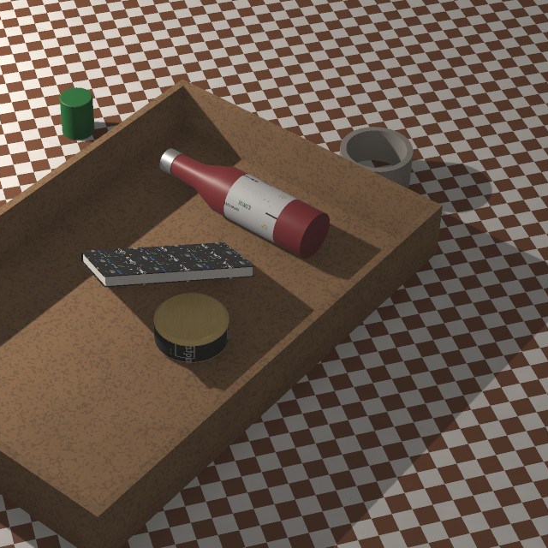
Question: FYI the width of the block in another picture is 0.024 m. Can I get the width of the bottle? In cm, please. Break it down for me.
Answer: Distance from the camera ≈ 191.3 cm
Endpoints: (232, 219), (254, 177)
Span in the image = √((254 - 232)² + (219 - 177)²) = 47 px
Focal length ≈ 1580 px
True span = distance from the camera × span in the image / focal length = 191.3 × 47 / 1580 = 5.7 cm
